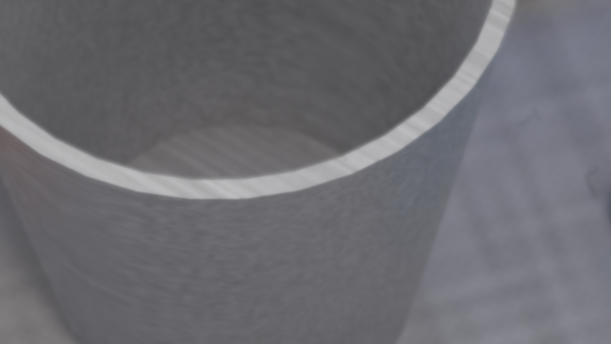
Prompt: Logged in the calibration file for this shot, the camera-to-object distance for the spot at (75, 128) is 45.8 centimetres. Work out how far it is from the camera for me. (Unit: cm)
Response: That's 45.8 centimetres.

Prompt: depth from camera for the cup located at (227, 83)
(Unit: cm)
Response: The camera is 47.2 centimetres from the cup located at (227, 83).

